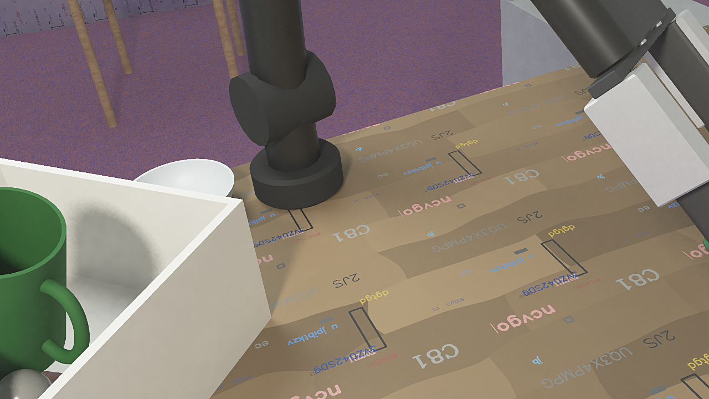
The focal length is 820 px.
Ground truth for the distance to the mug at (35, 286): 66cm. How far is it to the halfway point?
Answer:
33cm
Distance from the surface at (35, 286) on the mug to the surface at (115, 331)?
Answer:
8.1cm
